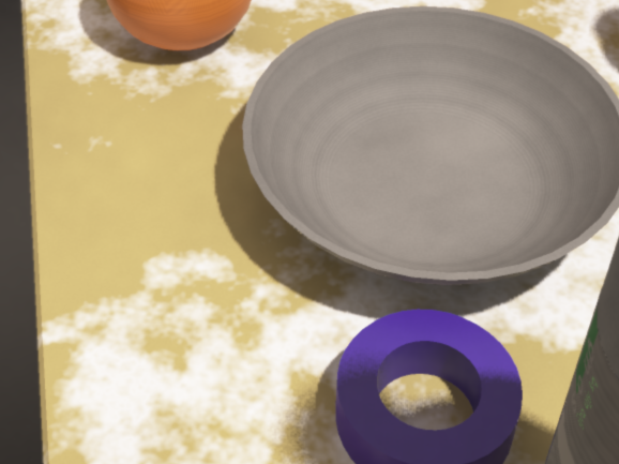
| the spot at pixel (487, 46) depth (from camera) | 17.5 inches. |
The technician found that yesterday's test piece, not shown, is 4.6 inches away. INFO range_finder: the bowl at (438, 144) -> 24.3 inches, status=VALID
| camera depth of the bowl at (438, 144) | 24.3 inches. |
